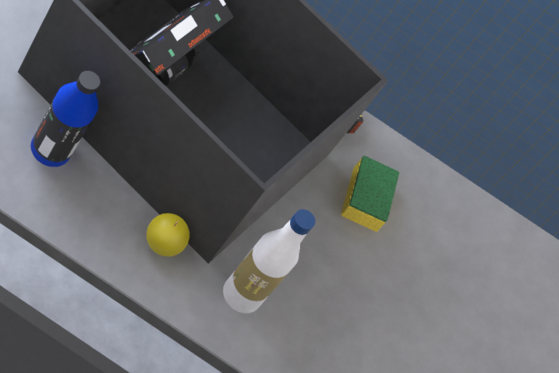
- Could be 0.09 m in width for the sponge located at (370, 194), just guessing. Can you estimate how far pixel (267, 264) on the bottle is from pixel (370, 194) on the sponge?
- 0.31 m
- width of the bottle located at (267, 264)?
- 0.06 m
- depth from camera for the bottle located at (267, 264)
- 2.45 m
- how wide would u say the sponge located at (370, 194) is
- 0.07 m
